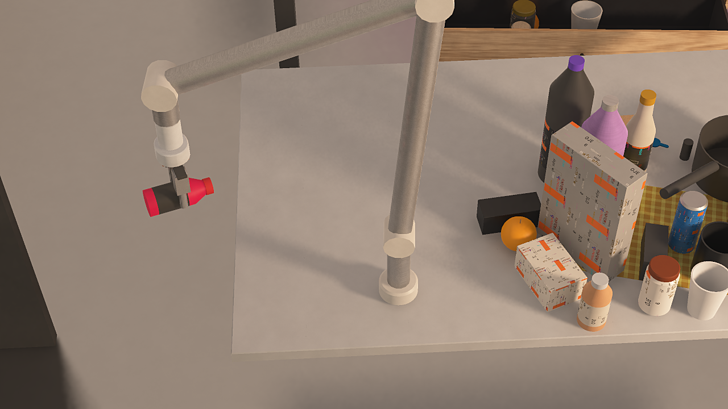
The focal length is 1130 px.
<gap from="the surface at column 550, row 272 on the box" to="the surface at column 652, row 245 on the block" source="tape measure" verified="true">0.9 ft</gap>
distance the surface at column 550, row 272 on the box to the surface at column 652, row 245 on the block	0.9 ft
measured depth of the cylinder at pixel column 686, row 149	9.9 ft
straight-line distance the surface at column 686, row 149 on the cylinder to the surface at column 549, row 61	1.7 ft
